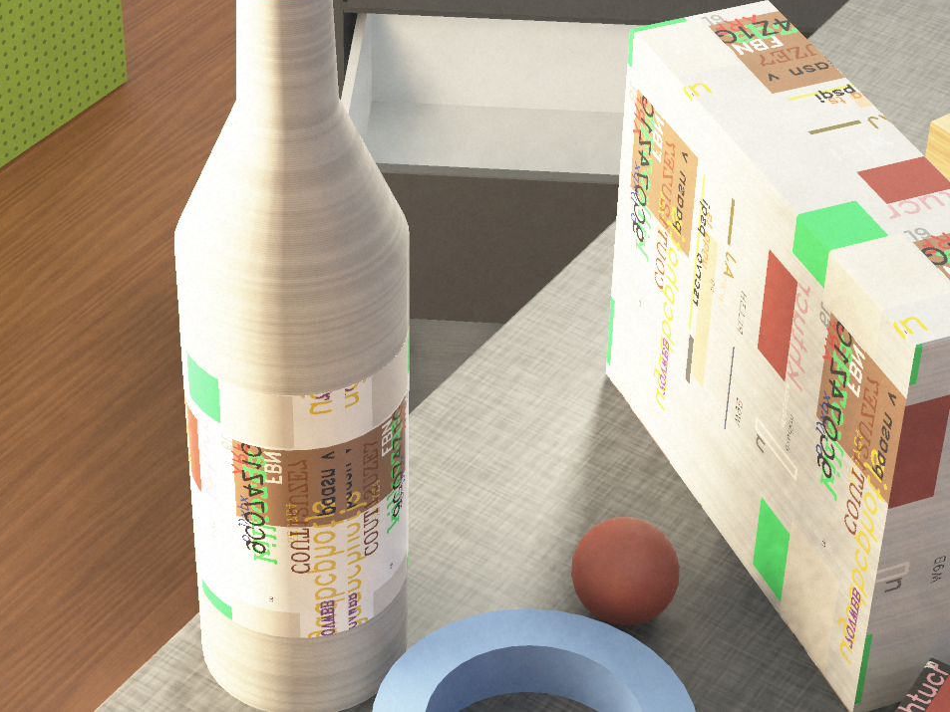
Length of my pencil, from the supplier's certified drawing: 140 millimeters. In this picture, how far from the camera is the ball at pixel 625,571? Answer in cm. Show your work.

Real size: about 3.9 cm
Edges: (571, 571), (679, 571)
Apparent size = 679 - 571 = 108 px
Focal length: about 2370 px
Distance = focal length * real size / apparent size = 2370 * 3.9 / 108 = 85.6 cm
